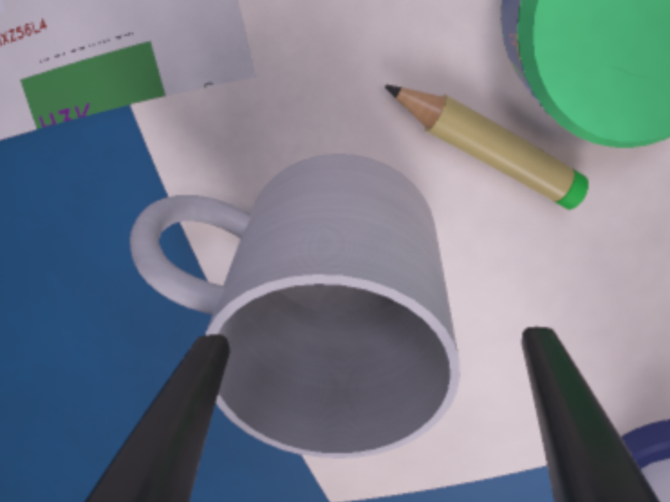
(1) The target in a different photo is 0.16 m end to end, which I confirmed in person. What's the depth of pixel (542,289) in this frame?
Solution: Somewhere near 0.253 m.
